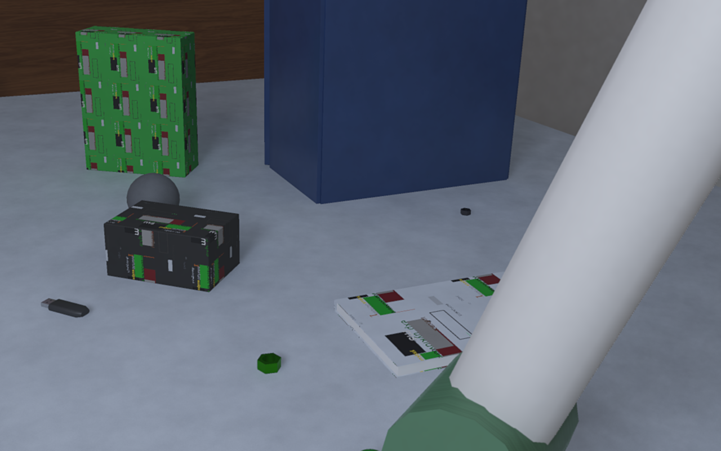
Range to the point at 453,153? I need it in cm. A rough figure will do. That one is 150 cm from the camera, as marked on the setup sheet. 150 cm
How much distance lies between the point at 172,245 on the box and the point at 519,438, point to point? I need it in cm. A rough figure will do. 67 cm
